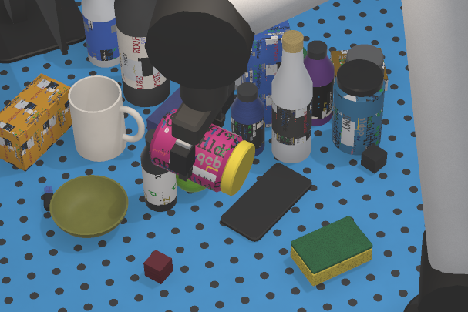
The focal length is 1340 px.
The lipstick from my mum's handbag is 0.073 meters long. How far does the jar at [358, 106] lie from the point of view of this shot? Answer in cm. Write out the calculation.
Actual size ≈ 14.8 cm
Edges: (356, 154), (360, 60)
Size in the image = √((360 − 356)² + (154 − 60)²) = 94 px
Depth = focal length × actual size ÷ size in the image = 1340 × 14.8 ÷ 94 = 211.0 cm
